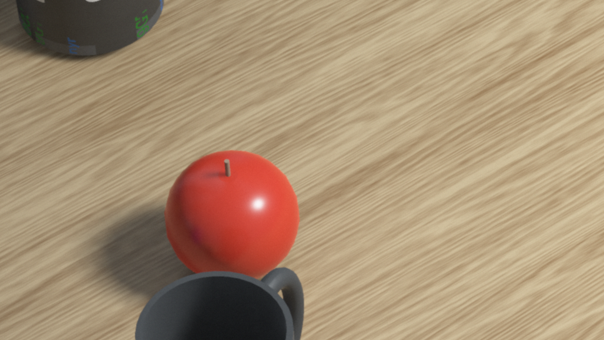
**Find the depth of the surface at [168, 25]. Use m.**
1.51m from the camera.

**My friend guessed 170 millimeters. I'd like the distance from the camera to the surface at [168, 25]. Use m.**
The camera is 1.51m from the surface at [168, 25].

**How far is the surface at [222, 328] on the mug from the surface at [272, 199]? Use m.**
Roughly 0.1m.

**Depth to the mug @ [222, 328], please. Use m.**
Roughly 1.27m from the viewpoint.

